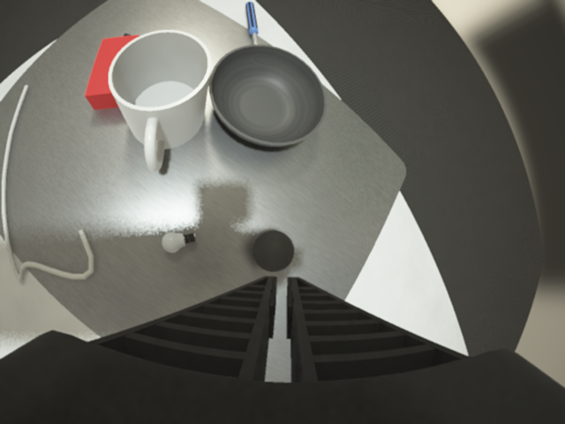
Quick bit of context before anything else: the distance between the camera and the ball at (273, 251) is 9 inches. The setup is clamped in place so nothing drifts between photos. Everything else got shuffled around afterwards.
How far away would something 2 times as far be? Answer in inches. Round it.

18

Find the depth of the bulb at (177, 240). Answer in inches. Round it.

9

